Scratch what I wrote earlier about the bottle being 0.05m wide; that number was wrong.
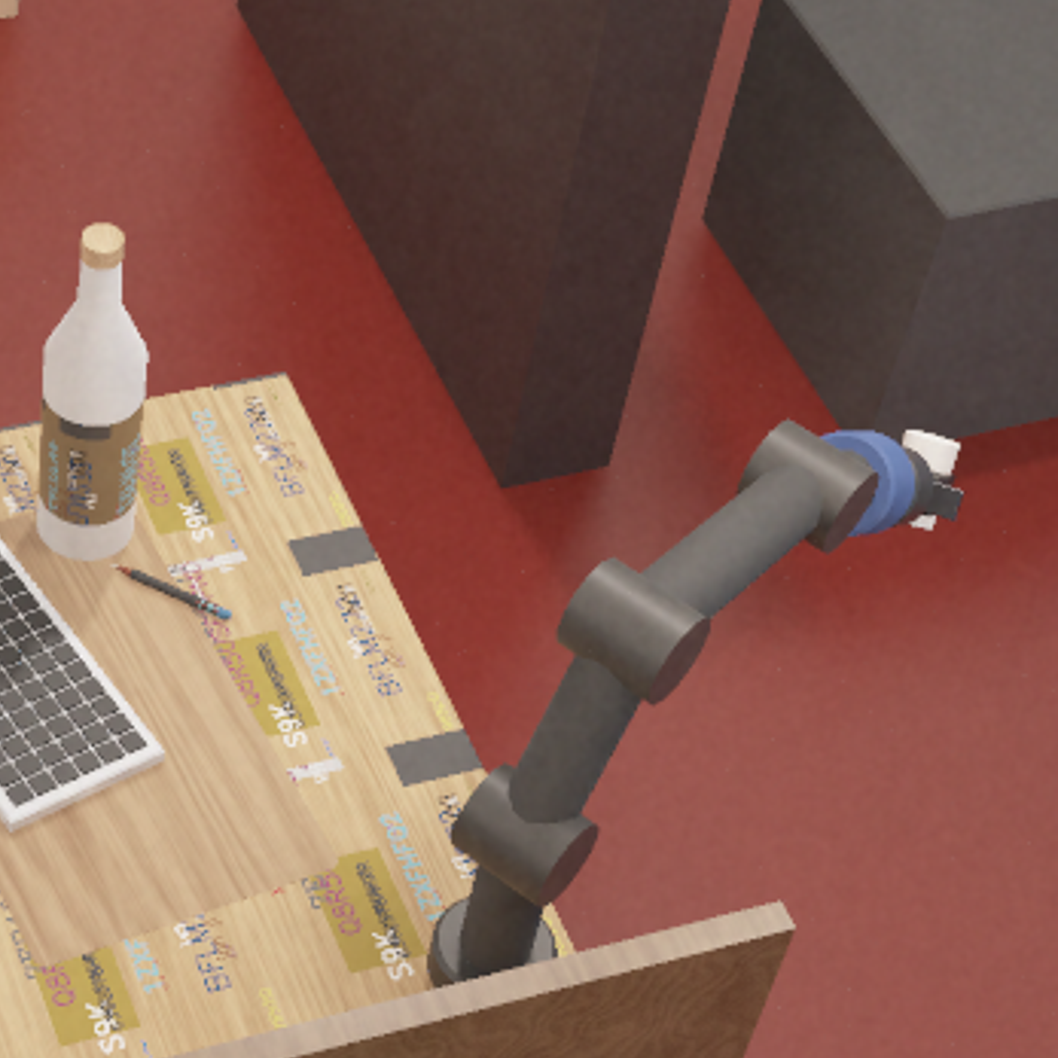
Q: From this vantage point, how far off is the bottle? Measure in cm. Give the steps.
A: Actual span: about 7.1 cm
Edge pixels: (45, 389), (143, 394)
Apparent span = sqrt((143 - 45)^2 + (394 - 389)^2) = 98 px
Focal length: about 2860 px
Depth = focal length * actual span / apparent span = 2860 * 7.1 / 98 = 207.2 cm
